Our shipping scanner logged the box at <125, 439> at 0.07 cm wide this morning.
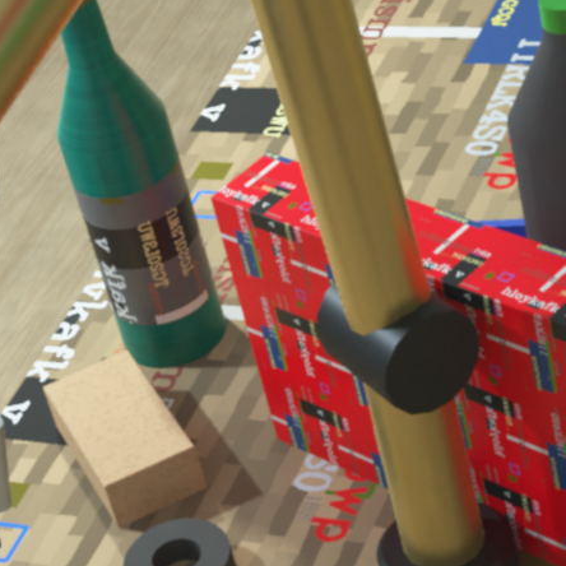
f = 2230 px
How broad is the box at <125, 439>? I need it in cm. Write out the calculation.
0.07 cm can't be right, so I'll go by the picture.
Depth ~ 147.9 cm
Opposite edges: (81, 464), (169, 410)
Size in the image = sqrt((169 - 81)**2 + (464 - 410)**2) = 103 px
Actual size = depth * size in the image / focal length = 147.9 * 103 / 2230 = 6.8 cm
